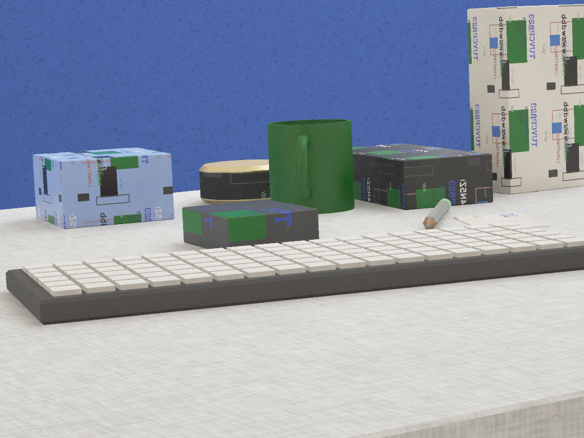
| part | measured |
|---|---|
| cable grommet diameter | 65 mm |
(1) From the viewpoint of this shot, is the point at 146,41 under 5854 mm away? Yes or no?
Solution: yes
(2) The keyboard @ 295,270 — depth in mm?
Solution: 886
